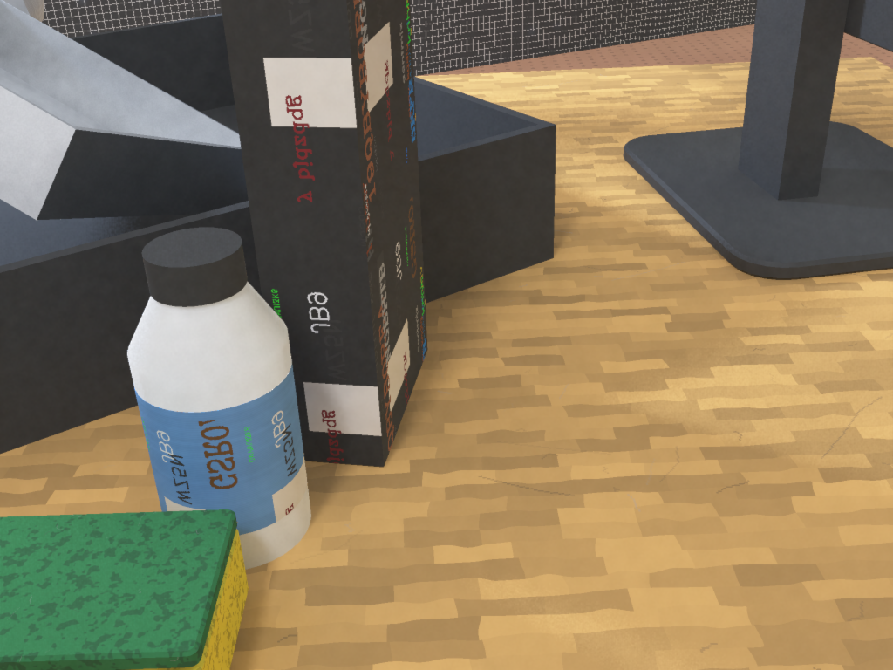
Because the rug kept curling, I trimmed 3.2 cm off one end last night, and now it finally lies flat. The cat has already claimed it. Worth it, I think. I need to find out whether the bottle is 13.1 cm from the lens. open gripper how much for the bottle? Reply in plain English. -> The width of the bottle is 4.9 cm.
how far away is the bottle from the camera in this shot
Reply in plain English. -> Measured from the camera, the bottle is 29.8 cm away.
